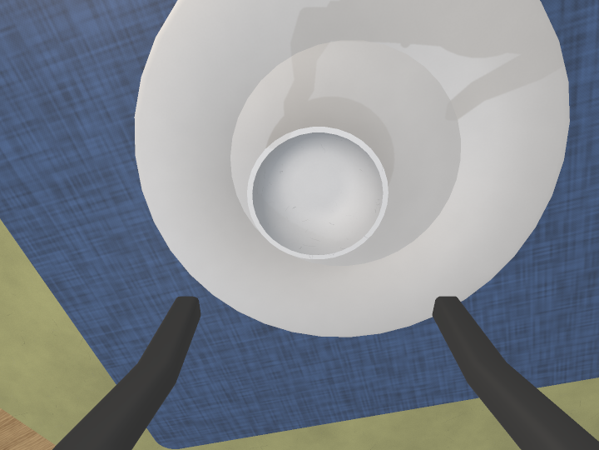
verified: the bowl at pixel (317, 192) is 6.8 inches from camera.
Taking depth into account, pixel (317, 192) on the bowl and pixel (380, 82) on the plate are 2.2 inches apart.
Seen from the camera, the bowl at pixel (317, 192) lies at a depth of 6.8 inches.
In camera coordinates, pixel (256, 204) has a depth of 6.3 inches.
